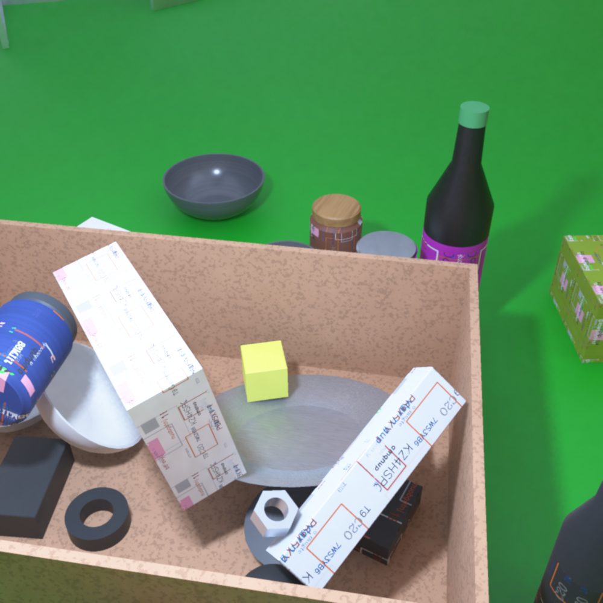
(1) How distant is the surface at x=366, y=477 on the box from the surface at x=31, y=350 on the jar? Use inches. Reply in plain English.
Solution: Straight-line distance, the surface at x=31, y=350 on the jar to the surface at x=366, y=477 on the box: 12.3 in.
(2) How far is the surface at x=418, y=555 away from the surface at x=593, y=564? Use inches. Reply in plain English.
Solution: The straight-line distance between the surface at x=418, y=555 and the surface at x=593, y=564 is 7.8 in.
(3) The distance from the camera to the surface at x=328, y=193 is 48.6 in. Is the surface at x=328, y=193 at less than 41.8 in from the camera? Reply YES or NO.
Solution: NO
